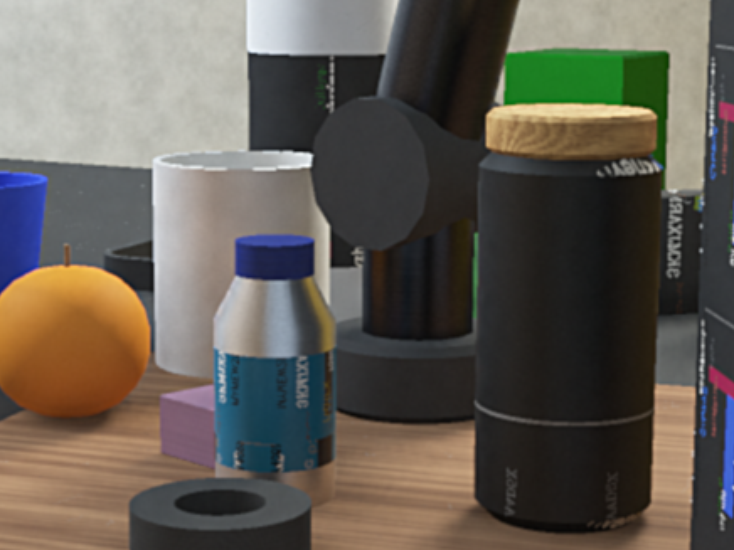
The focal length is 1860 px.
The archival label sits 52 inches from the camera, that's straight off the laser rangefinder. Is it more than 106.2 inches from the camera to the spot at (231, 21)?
yes

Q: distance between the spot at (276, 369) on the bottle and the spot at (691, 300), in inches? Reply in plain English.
Around 18.4 inches, point to point.

